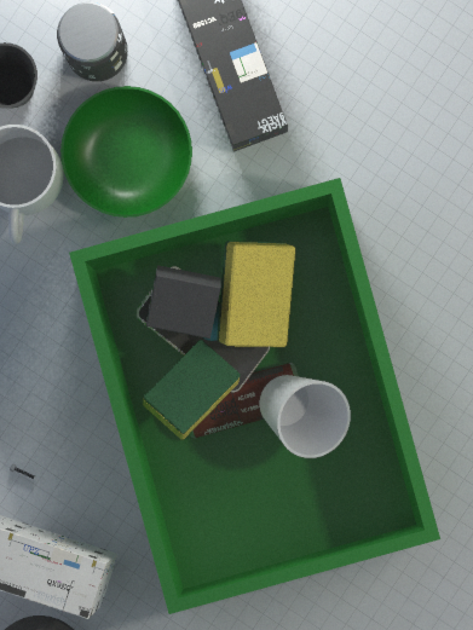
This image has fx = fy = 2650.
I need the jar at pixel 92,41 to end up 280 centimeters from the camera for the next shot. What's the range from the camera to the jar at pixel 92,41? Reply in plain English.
Somewhere near 285 centimeters.

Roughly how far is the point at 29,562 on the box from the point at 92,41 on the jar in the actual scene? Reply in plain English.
Around 56 centimeters, point to point.

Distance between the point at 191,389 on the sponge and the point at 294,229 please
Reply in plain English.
Straight line: 25 centimeters.

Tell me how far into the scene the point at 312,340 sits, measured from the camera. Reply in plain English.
The point at 312,340 sits about 299 centimeters away.

